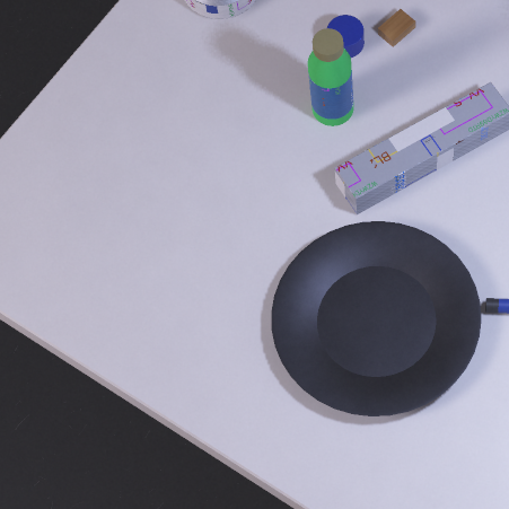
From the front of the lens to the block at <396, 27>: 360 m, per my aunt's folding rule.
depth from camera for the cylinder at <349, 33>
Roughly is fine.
1.8 m
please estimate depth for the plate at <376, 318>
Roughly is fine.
1.7 m
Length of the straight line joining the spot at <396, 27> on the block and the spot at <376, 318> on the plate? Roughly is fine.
0.3 m
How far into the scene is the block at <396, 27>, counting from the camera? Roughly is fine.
That 360 m doesn't fit this picture. I'd estimate 1.8 m.
